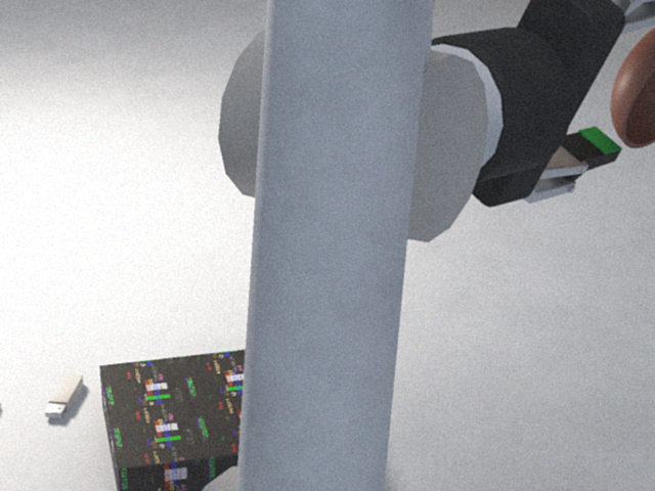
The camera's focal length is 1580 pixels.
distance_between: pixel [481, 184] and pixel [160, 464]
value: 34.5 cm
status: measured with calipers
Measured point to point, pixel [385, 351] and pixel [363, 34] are 17 cm apart.
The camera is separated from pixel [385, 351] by 82.3 cm.
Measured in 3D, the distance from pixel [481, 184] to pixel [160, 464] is 34.5 cm.
